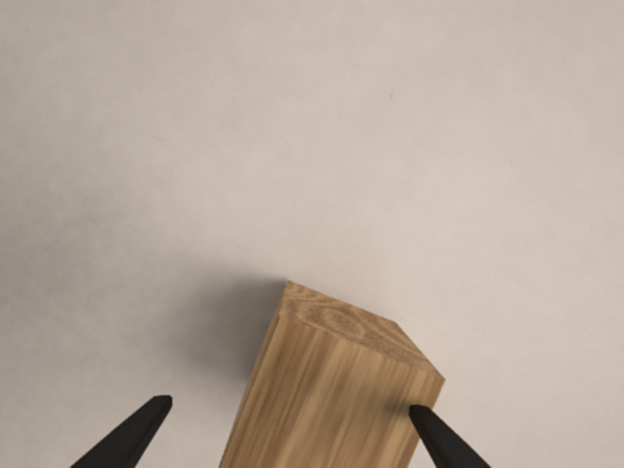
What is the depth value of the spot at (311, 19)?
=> approx. 16 cm
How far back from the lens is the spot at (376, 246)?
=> approx. 17 cm
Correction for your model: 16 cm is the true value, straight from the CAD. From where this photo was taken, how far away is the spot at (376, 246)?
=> 16 cm
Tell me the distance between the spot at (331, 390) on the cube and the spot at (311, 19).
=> approx. 16 cm
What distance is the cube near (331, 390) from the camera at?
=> approx. 10 cm
